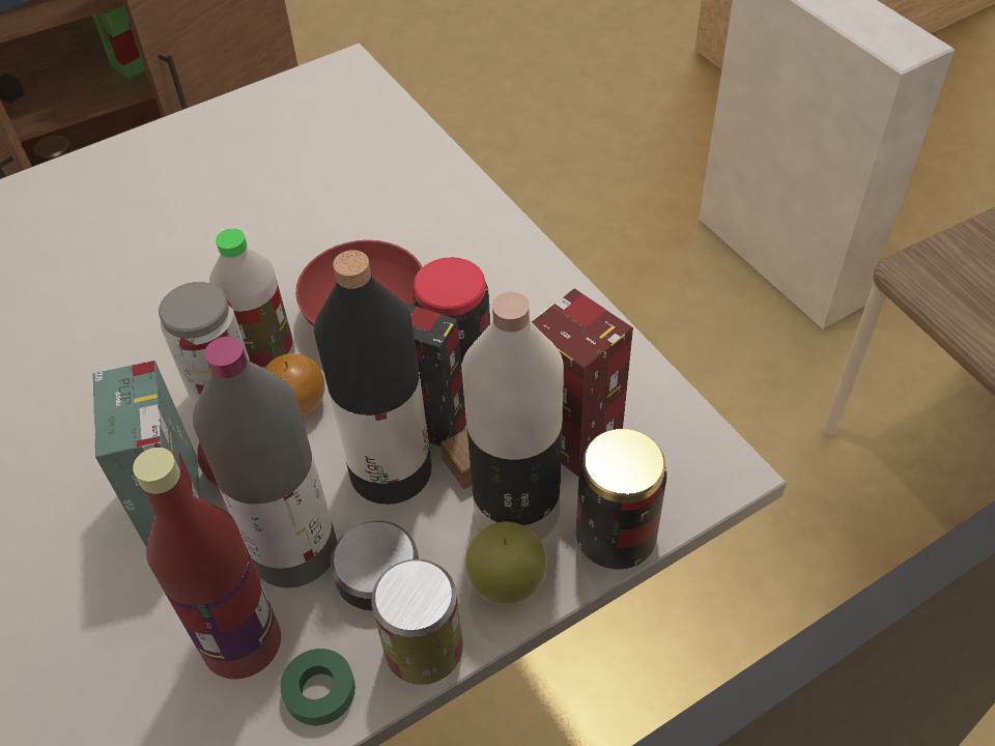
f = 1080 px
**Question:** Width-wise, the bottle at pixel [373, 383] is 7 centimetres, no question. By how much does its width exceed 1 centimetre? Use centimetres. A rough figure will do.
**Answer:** 6 centimetres

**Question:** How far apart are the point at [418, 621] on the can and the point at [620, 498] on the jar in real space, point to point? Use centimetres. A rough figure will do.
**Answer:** 17 centimetres

